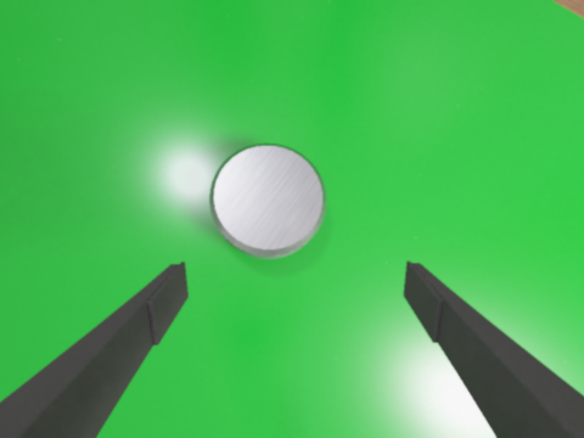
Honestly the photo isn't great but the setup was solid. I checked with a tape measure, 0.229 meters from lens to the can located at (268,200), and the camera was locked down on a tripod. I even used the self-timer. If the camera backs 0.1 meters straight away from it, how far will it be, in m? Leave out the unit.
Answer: 0.329
